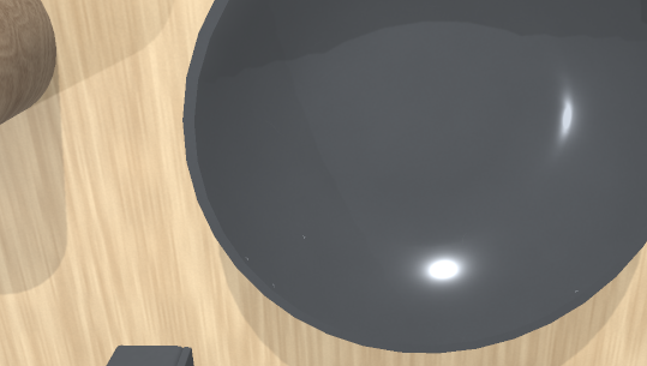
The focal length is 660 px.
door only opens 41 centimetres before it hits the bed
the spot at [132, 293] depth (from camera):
23.3 centimetres
